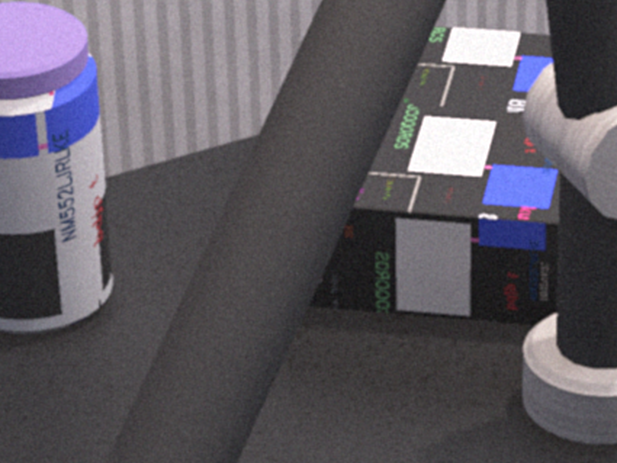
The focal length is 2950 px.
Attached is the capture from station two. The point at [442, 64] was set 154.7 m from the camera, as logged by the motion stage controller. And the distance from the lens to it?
About 154.7 cm, going by the photo. Is 154.7 m a typo?
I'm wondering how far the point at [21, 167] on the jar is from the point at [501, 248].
about 23.4 cm
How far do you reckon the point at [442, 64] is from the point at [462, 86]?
about 2.5 cm
